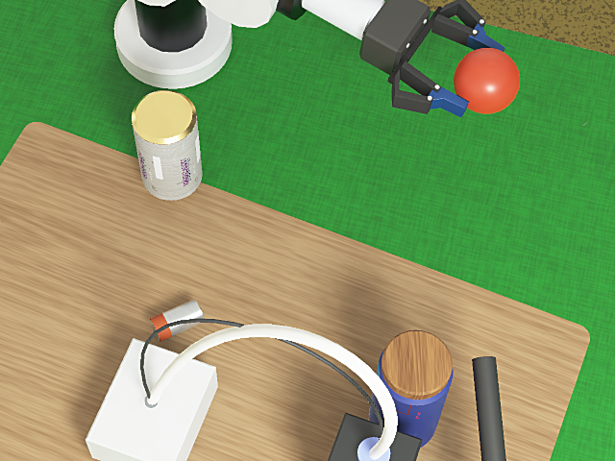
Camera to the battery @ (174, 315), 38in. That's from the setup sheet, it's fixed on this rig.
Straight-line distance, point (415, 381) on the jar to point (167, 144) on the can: 10.7in.
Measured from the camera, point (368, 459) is 32.7in away.
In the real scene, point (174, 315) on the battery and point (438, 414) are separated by 8.6in, point to point.
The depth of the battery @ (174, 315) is 38in.
